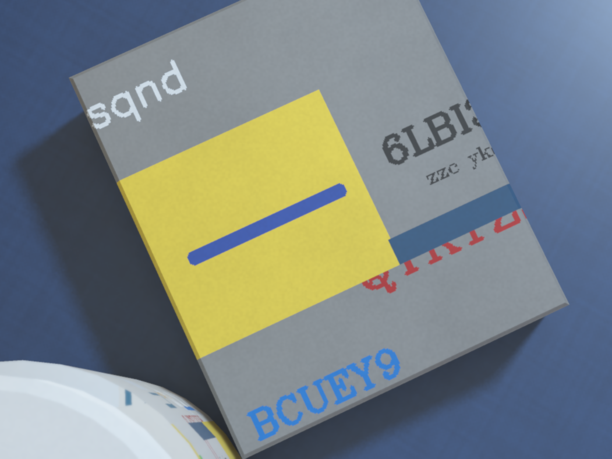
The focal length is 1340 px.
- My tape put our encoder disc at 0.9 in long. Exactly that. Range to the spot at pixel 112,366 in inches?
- 11.8 in
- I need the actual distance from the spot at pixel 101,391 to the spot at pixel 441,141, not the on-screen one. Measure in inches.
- 4.2 in
